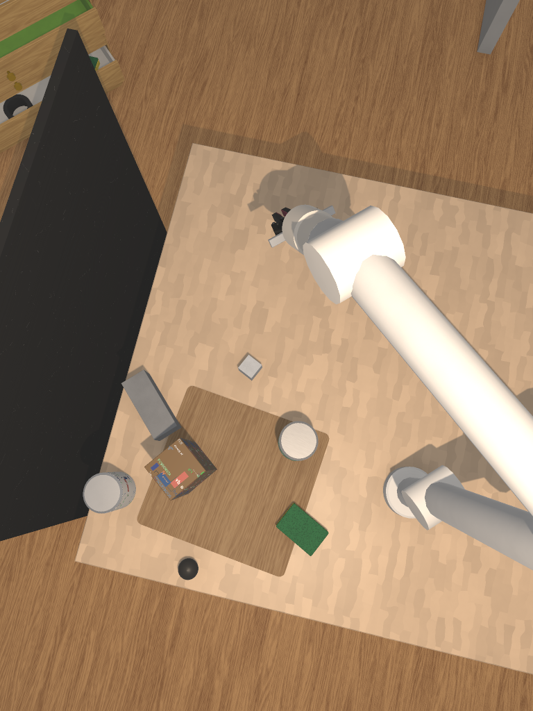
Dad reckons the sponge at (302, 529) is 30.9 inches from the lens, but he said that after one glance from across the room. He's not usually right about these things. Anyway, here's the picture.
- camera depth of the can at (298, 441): 40.3 inches
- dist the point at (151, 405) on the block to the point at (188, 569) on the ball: 12.7 inches
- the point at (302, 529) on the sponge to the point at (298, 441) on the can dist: 7.4 inches
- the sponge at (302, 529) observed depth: 42.3 inches
